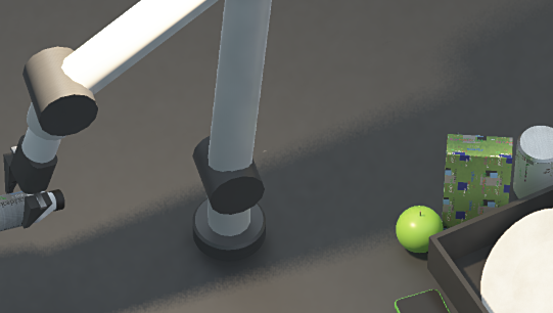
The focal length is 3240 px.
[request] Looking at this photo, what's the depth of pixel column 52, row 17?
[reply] 513 centimetres.
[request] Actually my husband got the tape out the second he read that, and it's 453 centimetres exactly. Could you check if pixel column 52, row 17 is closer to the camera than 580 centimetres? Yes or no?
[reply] Yes.
